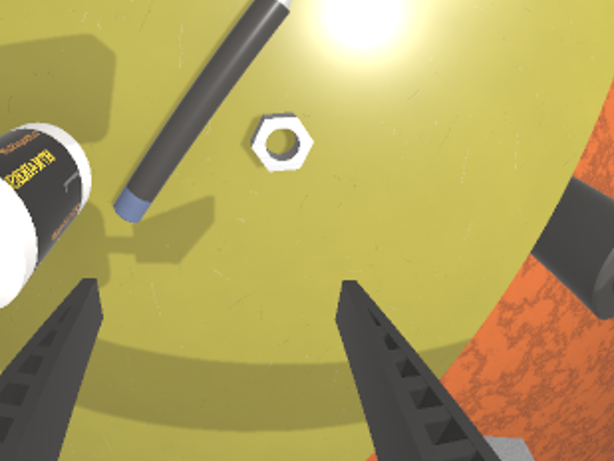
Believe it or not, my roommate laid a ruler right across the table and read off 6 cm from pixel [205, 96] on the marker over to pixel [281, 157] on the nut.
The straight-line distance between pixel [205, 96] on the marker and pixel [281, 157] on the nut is 6 cm.
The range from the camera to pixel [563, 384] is 183 cm.
